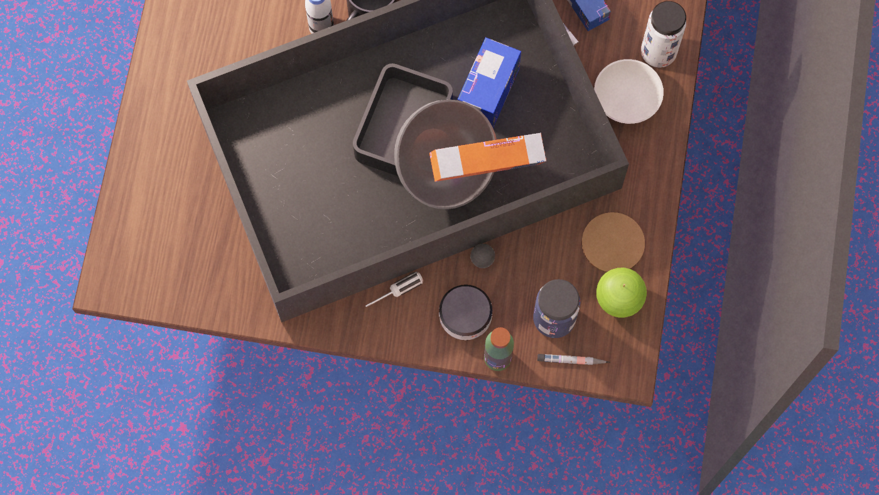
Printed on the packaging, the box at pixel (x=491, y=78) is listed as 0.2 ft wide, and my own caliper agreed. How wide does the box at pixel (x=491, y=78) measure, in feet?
0.2
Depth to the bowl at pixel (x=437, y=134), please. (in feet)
8.2
